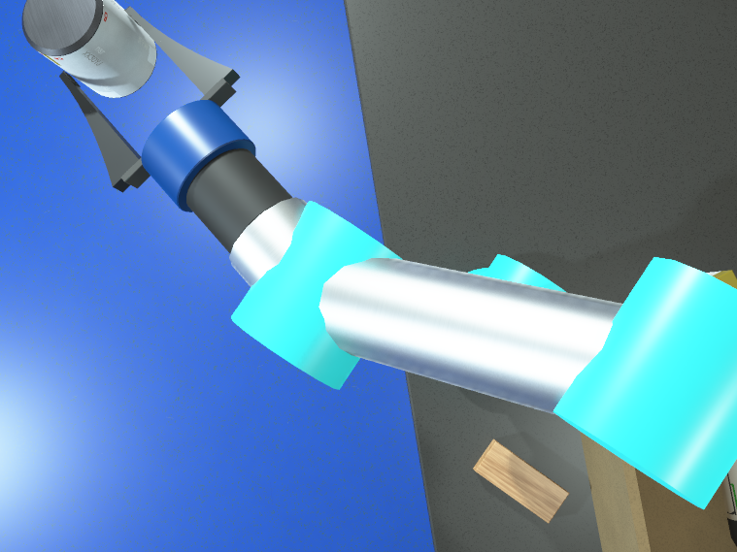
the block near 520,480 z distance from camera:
110.8 cm
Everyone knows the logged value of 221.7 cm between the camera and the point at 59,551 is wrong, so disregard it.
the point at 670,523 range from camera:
112.7 cm
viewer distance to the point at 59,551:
203.2 cm
